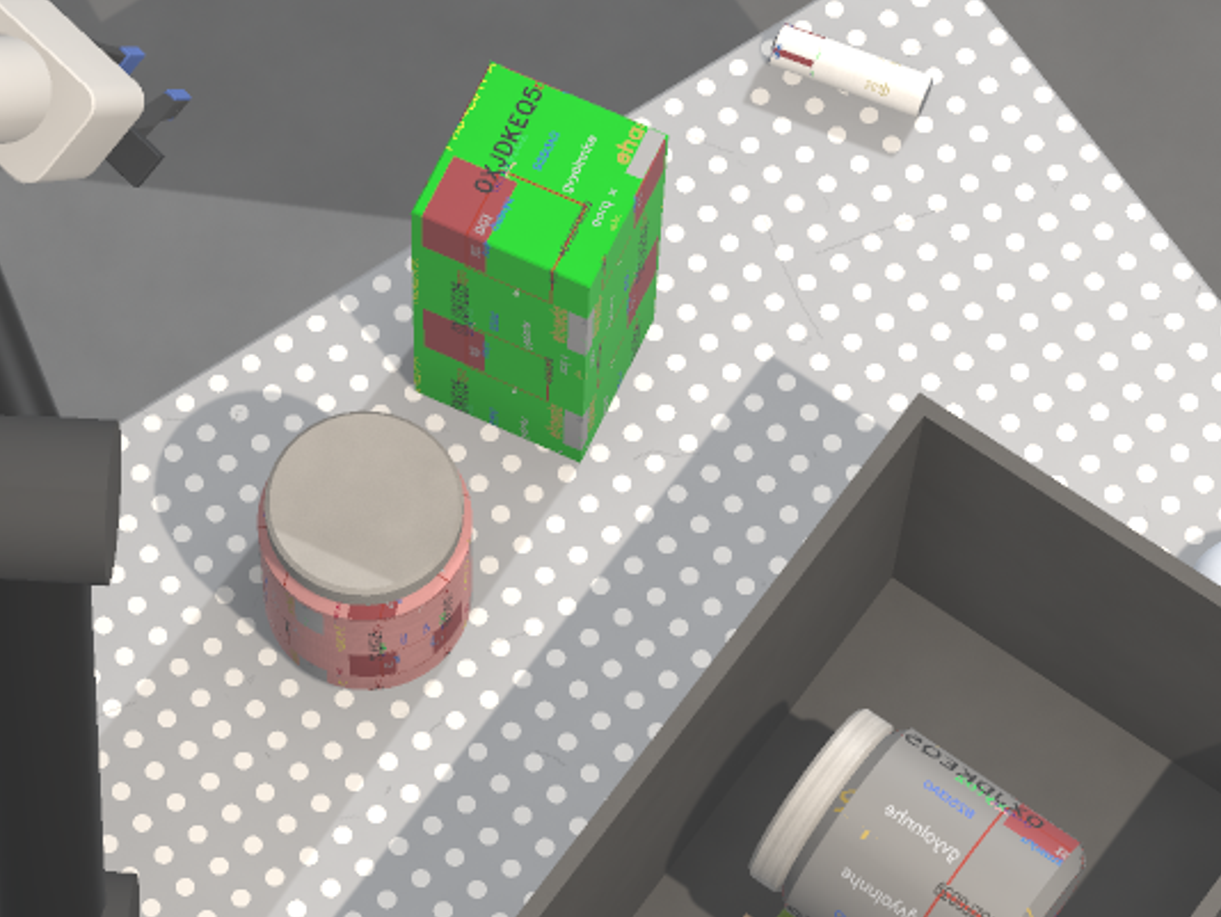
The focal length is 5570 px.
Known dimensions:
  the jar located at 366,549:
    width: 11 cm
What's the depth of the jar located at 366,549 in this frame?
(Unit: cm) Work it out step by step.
Actual size = 11.0 cm (from the question)
Opposite edges: (259, 551), (472, 551)
Size in the image = 472 − 259 = 213 px
Depth = focal length × actual size / size in the image = 5570 × 11.0 / 213 = 287.7 cm
